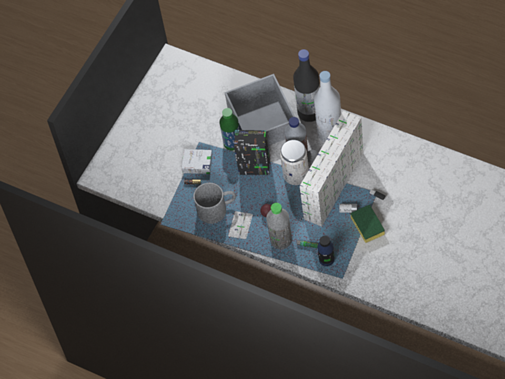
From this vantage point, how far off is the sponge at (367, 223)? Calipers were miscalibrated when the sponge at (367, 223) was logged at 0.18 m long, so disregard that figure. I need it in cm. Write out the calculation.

Actual span: about 10.2 cm
Edge pixels: (359, 209), (376, 238)
Apparent span = sqrt((376 - 359)^2 + (238 - 209)^2) = 34 px
Focal length: about 1680 px
Distance = focal length * actual span / apparent span = 1680 * 10.2 / 34 = 504.0 cm
